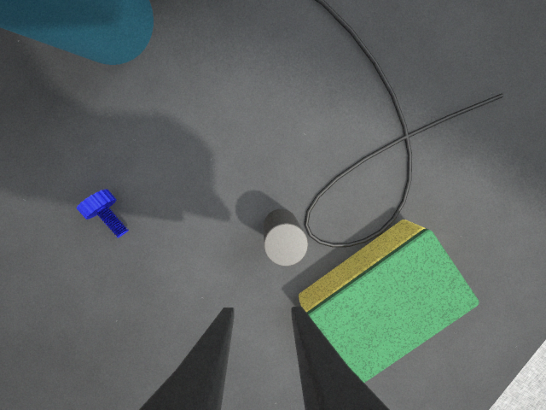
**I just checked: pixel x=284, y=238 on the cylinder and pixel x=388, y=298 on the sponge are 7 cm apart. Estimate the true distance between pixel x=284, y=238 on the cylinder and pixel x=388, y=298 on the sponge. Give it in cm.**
7 cm

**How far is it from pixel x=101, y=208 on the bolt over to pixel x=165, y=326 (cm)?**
8 cm

